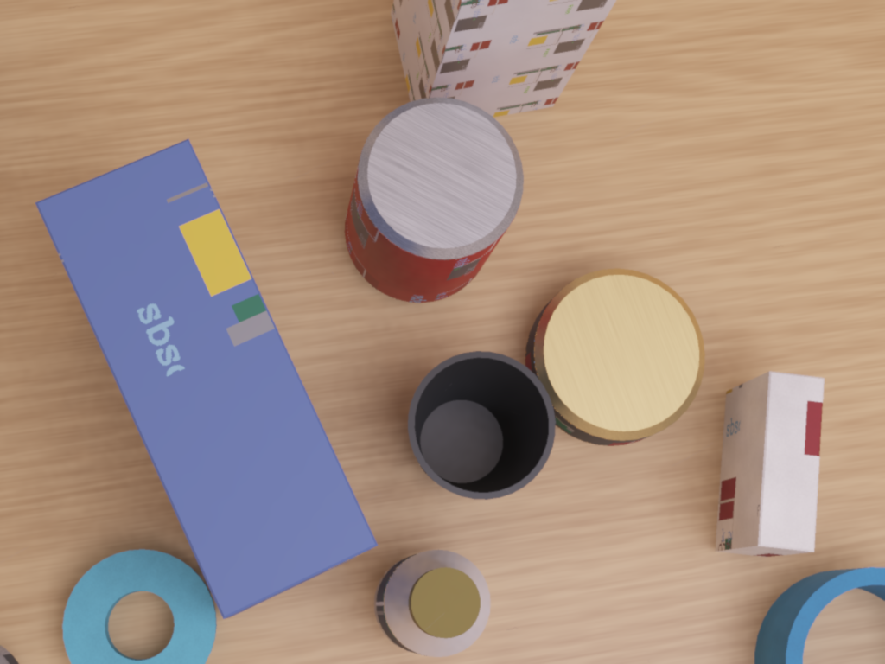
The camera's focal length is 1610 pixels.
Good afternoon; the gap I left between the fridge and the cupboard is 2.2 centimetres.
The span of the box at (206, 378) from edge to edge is 6.1 centimetres.
